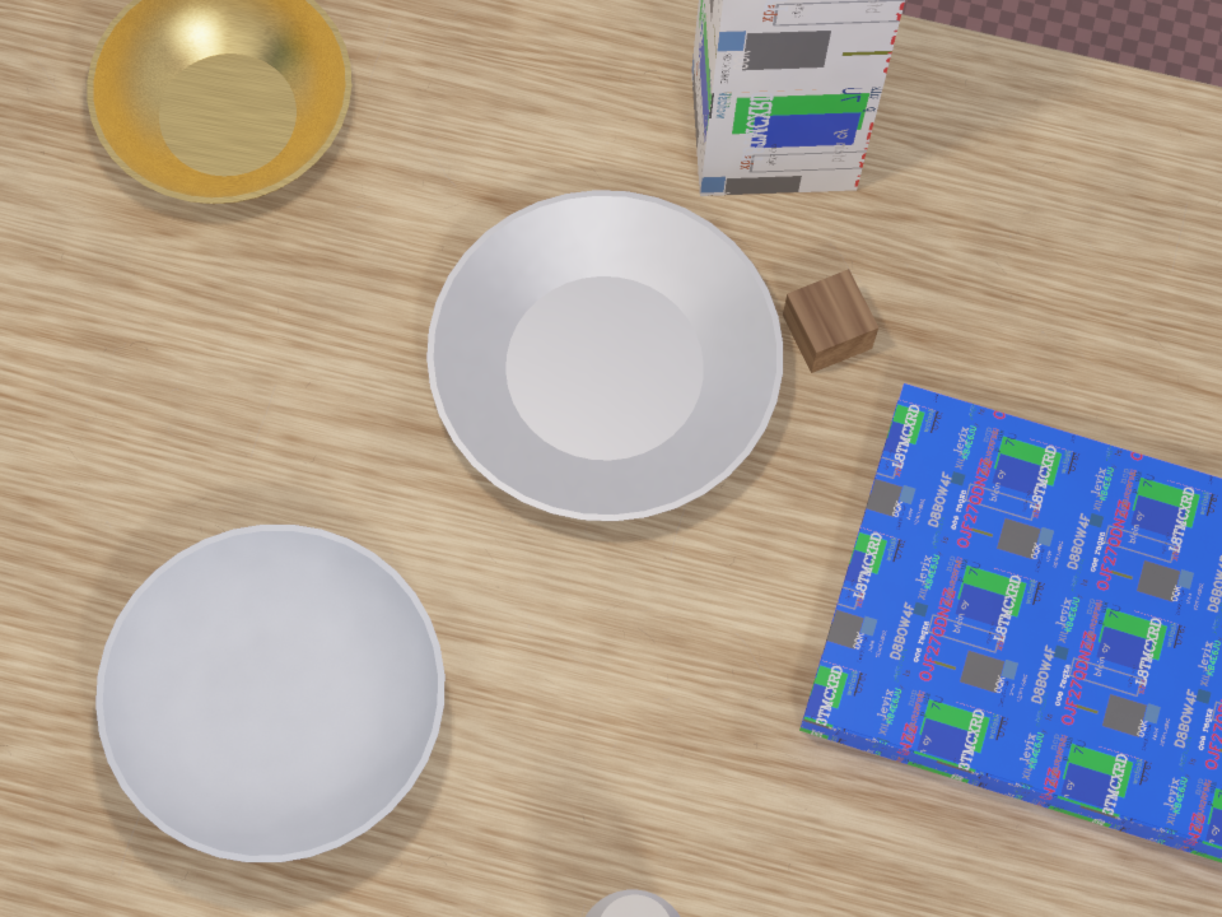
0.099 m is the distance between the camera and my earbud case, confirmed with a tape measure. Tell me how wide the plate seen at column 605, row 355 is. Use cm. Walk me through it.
Distance from the camera ~ 116.4 cm
Opposite edges: (428, 355), (782, 355)
Size in the image = 782 - 428 = 354 px
Focal length ~ 2490 px
Actual size = distance from the camera * size in the image / focal length = 116.4 * 354 / 2490 = 16.5 cm
